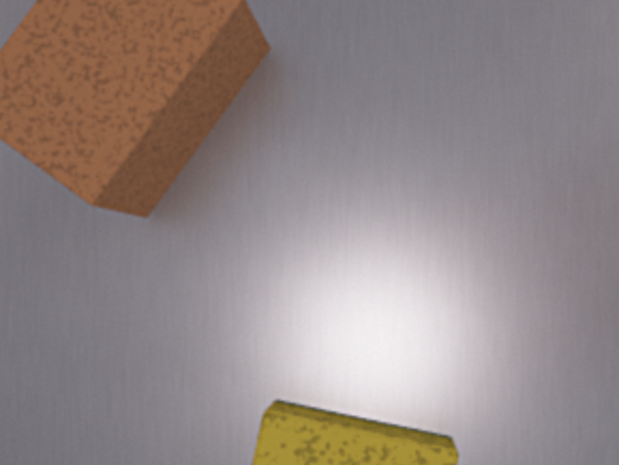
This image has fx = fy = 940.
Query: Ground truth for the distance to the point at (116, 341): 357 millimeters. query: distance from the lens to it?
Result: No need to estimate: it's 357 millimeters.
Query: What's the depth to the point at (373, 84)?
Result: The depth is 353 millimeters.
